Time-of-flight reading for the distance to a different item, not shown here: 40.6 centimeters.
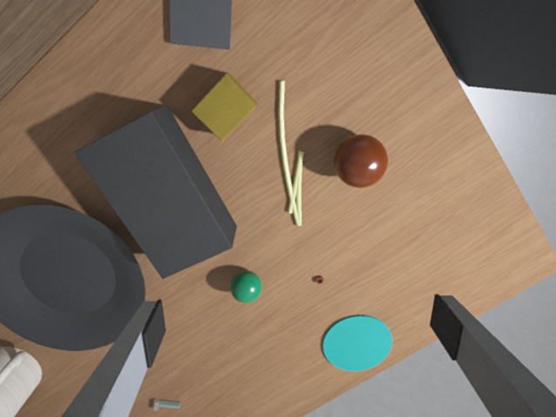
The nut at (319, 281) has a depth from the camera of 47 centimeters.
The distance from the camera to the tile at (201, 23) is 35.5 centimeters.
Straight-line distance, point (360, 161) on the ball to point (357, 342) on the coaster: 27.8 centimeters.
